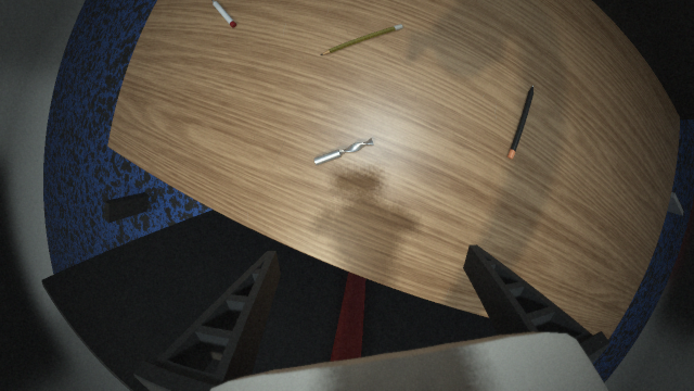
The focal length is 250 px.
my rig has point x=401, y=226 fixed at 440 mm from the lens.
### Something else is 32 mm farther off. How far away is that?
472 mm

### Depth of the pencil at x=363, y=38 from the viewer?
385 mm

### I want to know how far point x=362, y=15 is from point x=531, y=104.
372 mm

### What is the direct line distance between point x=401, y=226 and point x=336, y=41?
359 mm

